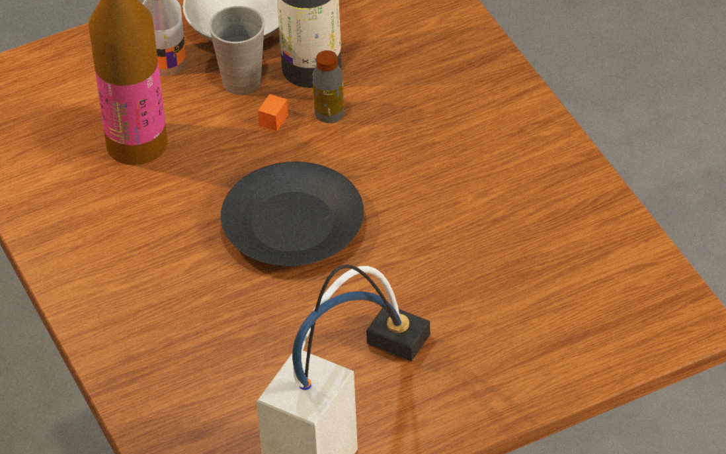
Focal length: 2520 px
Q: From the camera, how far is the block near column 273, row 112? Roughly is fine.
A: around 3.6 m
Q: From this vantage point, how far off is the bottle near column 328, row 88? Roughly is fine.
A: around 3.6 m
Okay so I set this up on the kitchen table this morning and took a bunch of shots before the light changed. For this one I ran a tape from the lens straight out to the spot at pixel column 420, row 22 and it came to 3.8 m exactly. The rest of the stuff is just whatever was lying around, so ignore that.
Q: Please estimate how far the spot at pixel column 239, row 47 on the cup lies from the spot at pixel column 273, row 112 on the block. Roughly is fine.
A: around 0.1 m
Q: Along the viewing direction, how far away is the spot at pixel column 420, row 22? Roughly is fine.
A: 3.8 m
